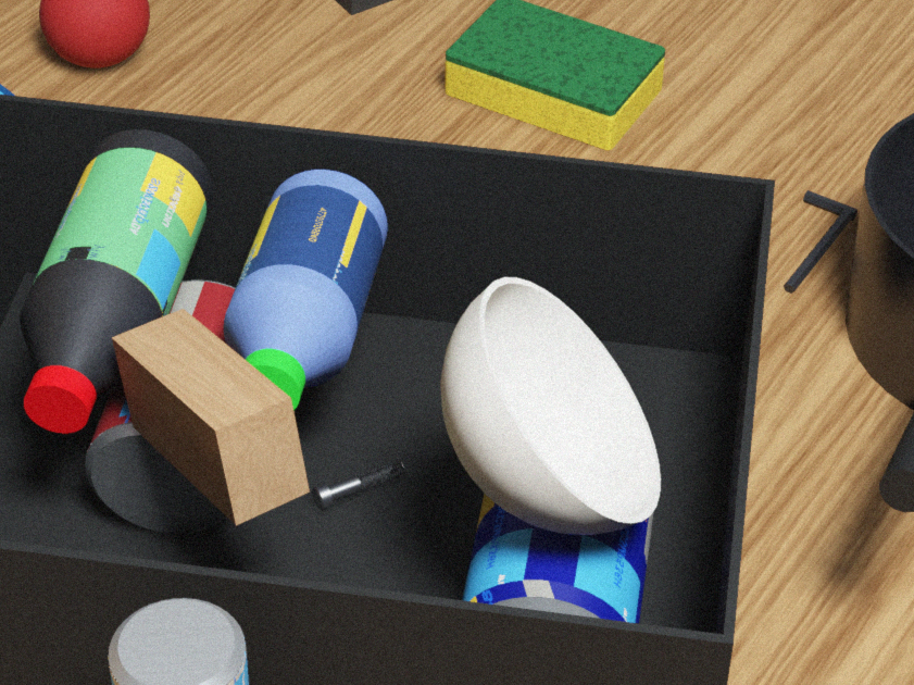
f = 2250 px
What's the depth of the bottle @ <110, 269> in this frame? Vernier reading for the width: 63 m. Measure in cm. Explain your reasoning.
63 m can't be right, so I'll go by the picture.
Actual size ~ 6.3 cm
Endpoints: (46, 254), (169, 310)
Apparent size = sqrt((169 - 46)**2 + (310 - 254)**2) = 135 px
Depth = focal length * actual size / apparent size = 2250 * 6.3 / 135 = 105.0 cm
